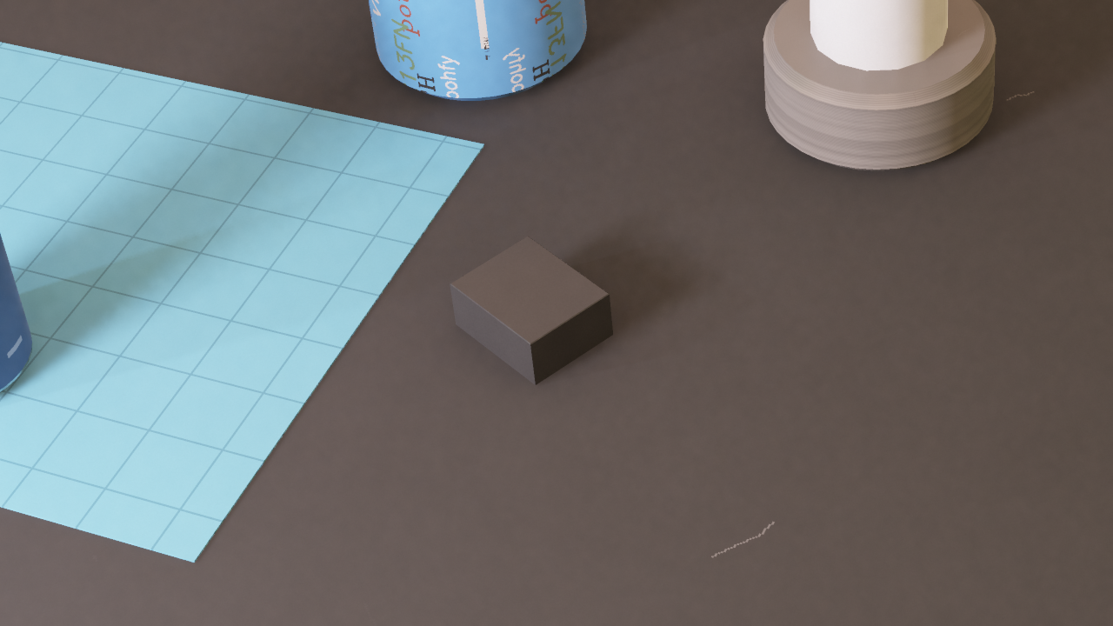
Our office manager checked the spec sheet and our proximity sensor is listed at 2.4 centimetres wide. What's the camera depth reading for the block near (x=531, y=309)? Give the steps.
True size ≈ 4.8 cm
Edges: (477, 267), (587, 351)
Apparent size = √((587 - 477)² + (351 - 267)²) = 138 px
Focal length ≈ 2540 px
Depth = focal length × true size / apparent size = 2540 × 4.8 / 138 = 88.3 cm
